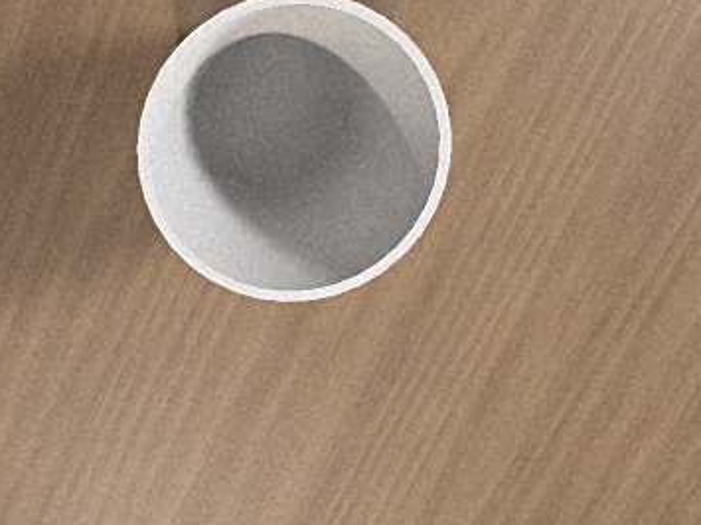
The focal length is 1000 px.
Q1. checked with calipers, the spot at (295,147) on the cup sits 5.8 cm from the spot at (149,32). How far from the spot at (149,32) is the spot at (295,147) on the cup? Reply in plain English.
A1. No need to estimate: it's 5.8 cm.

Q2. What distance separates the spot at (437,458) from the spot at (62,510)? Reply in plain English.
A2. I get 13.4 cm.

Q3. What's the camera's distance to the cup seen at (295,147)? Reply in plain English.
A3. 31.7 cm from the camera.

